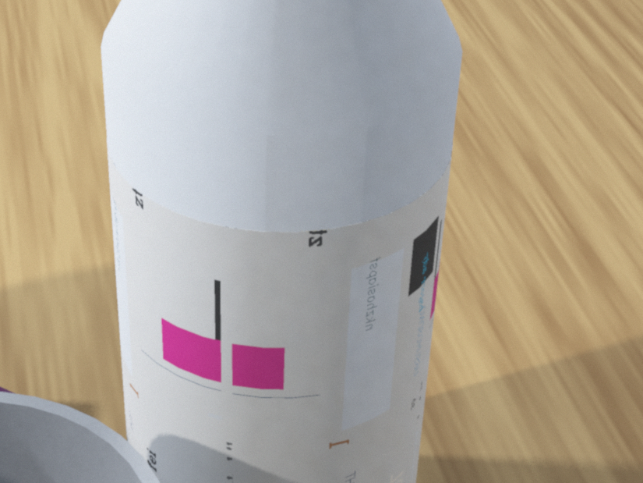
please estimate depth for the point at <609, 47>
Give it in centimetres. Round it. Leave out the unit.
58
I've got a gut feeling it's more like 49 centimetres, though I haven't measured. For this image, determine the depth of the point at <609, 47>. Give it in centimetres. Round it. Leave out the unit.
58
